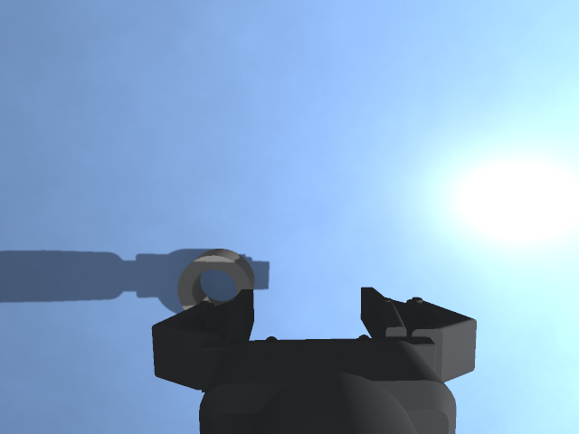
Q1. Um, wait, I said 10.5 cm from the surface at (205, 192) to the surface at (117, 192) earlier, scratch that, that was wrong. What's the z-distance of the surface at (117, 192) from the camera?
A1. Close to 21.5 cm.

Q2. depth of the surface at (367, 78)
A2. Estimated at 20.1 cm.

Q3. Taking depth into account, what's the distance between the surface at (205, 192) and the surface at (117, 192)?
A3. The distance is about 6.6 cm.

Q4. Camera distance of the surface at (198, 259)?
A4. It's 20.2 cm away.

